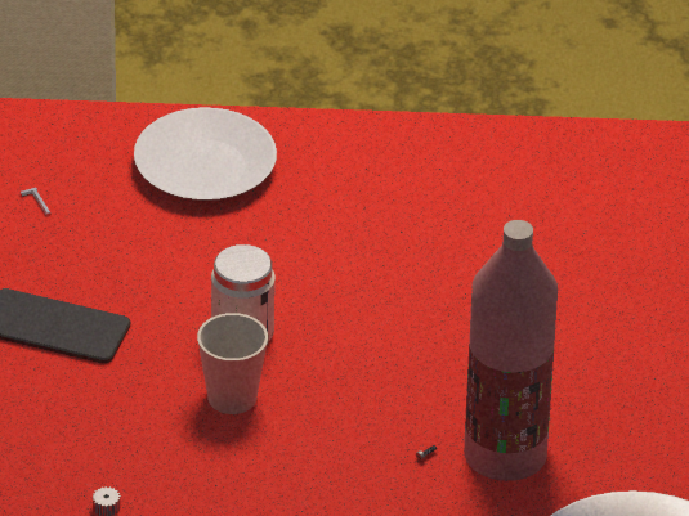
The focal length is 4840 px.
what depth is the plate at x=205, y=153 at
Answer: 5.4 m.
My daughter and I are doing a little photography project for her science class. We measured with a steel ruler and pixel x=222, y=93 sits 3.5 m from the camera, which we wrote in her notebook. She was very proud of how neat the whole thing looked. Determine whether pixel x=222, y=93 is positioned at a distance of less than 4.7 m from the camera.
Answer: Yes.
